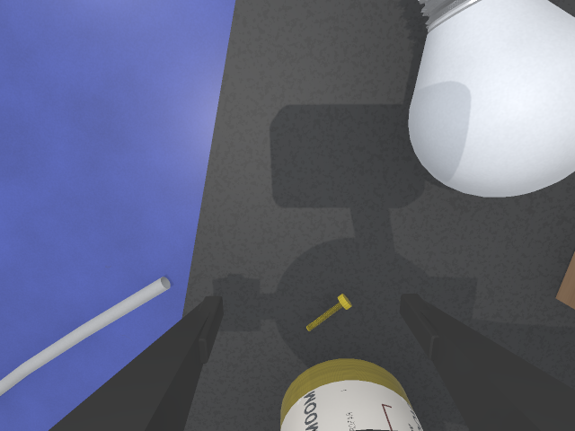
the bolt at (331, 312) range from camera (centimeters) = 14.6
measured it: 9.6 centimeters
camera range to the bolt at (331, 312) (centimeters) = 9.6
